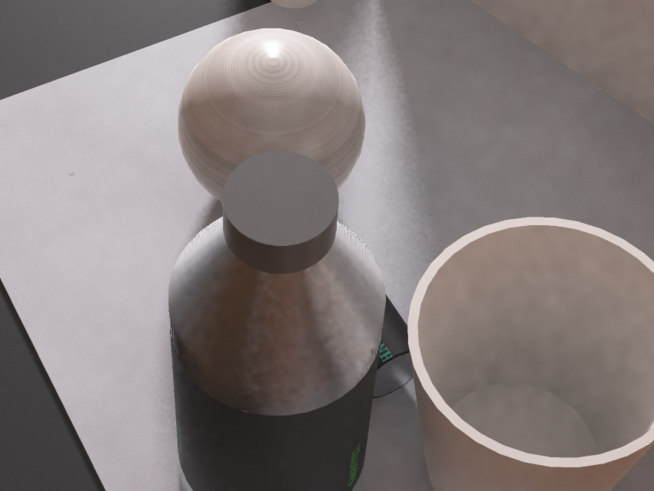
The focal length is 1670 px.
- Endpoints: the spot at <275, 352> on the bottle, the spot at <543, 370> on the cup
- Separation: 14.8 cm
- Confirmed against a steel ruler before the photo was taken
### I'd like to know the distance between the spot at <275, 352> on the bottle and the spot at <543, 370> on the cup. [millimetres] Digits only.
148

